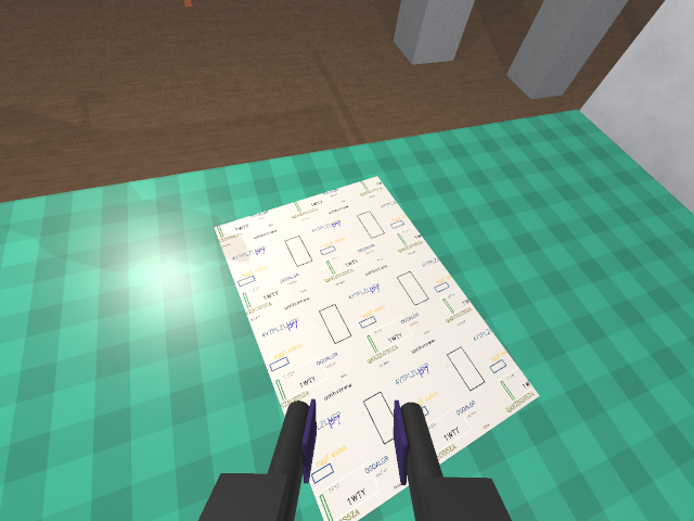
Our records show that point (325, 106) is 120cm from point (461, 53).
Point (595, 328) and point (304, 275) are 30.6cm apart.
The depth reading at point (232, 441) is 24.7cm.
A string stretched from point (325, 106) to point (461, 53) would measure 120cm.
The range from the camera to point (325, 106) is 178.8cm.
